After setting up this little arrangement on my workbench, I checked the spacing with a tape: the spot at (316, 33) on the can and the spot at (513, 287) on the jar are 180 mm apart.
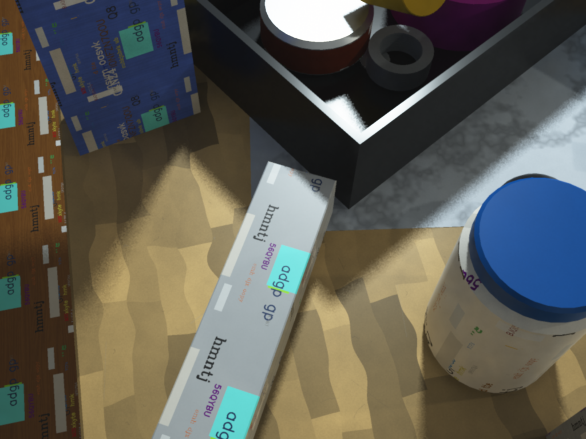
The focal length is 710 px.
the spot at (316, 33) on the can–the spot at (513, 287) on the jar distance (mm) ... 180
